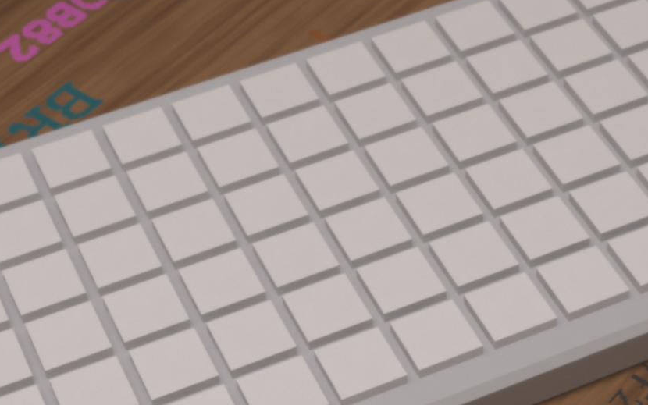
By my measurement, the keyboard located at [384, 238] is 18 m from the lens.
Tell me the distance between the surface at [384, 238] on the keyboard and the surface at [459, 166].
Somewhere around 1.3 inches.
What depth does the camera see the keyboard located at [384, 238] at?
18 m can't be right. It looks like about 17.8 inches.
